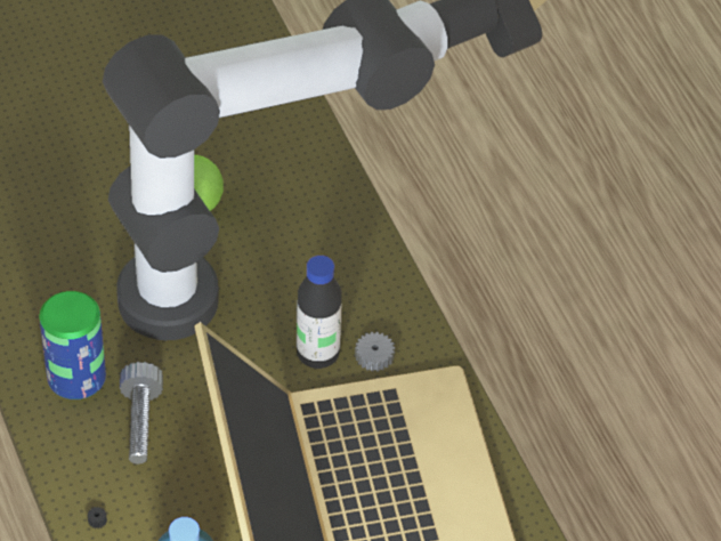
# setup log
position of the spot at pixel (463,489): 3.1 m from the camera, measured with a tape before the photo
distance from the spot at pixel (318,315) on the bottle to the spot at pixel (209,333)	0.2 m
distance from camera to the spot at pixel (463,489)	3.1 m
